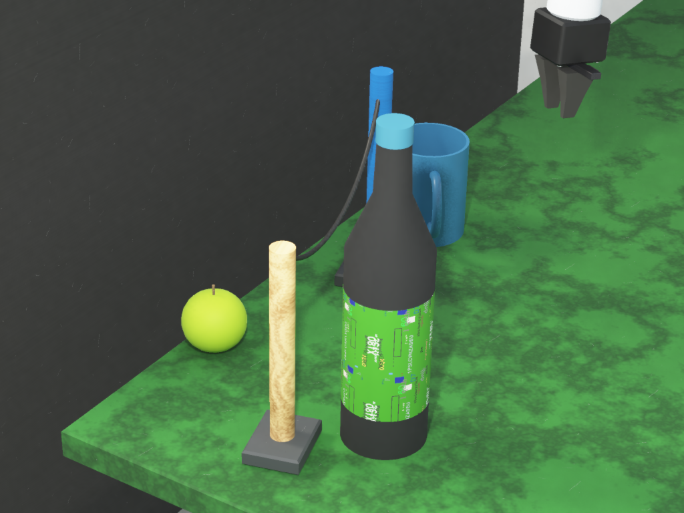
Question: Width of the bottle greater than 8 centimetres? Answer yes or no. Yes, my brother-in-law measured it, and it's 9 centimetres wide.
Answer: Yes

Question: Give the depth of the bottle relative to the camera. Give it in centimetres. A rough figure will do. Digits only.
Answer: 164

